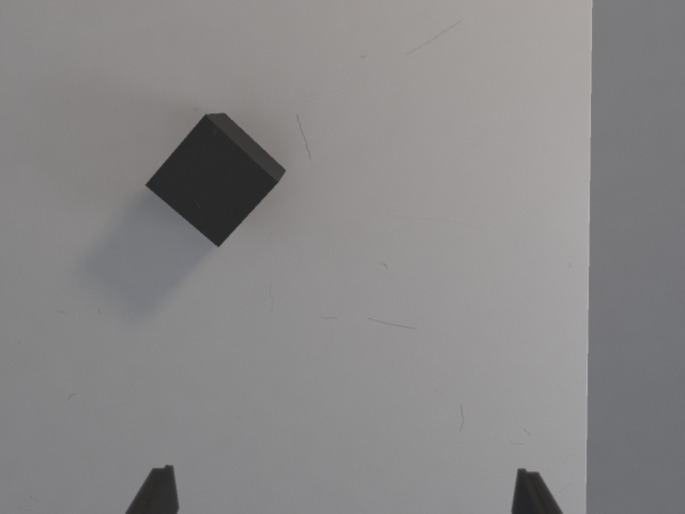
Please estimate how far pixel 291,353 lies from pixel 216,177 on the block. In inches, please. approx 5.9 in
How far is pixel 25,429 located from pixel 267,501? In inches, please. About 7.7 in apart.
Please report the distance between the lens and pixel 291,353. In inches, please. Its depth is about 14.2 in.
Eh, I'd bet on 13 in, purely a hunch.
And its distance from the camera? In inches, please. About 14.2 in.
